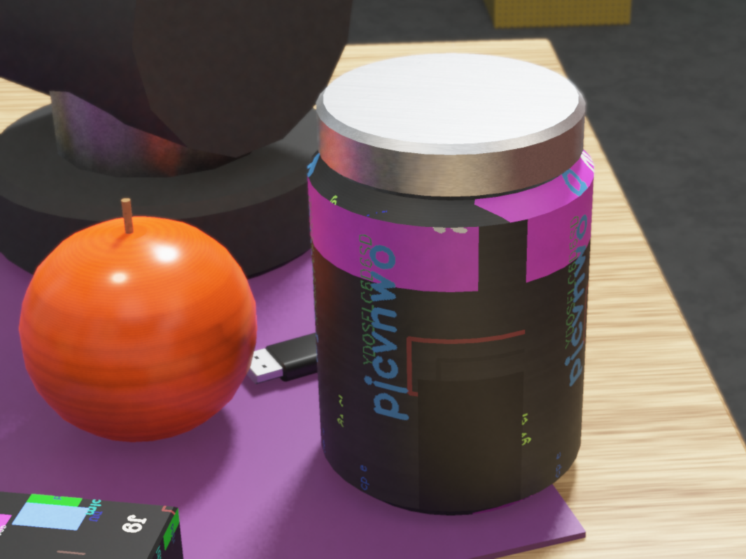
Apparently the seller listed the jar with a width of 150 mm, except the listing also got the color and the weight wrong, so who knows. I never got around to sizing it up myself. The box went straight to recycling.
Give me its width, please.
Roughly 73 mm.
